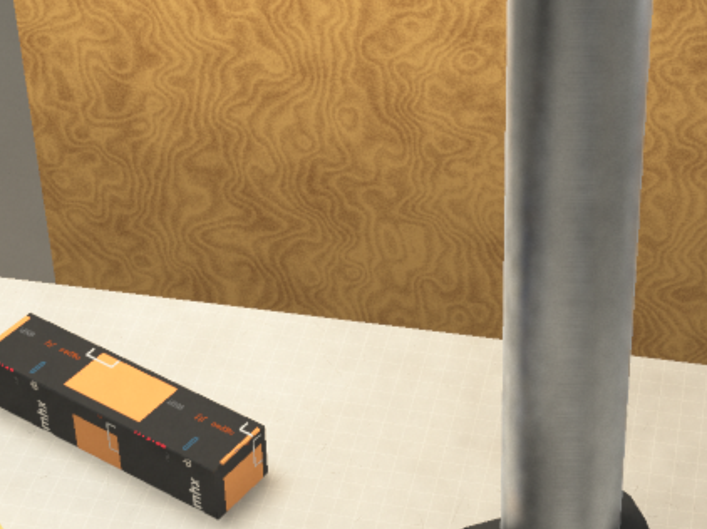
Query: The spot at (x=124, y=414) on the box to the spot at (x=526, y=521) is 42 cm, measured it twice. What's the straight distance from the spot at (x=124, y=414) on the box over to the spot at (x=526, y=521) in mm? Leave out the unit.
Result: 420
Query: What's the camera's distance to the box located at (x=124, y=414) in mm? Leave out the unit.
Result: 1093
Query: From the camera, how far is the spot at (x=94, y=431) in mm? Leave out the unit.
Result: 1107
